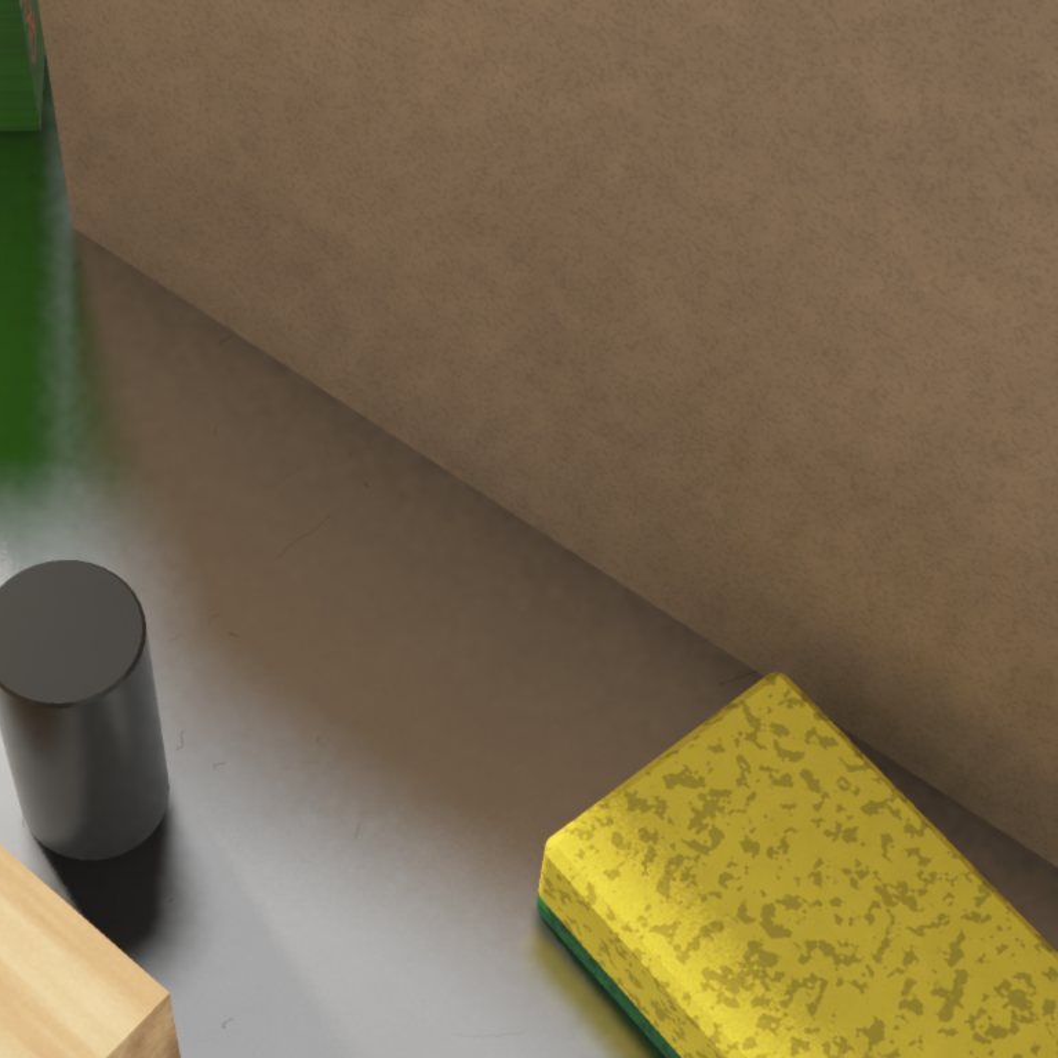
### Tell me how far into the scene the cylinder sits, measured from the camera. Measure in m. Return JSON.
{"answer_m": 0.445}

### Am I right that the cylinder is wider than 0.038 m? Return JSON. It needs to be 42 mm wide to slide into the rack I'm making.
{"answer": false}

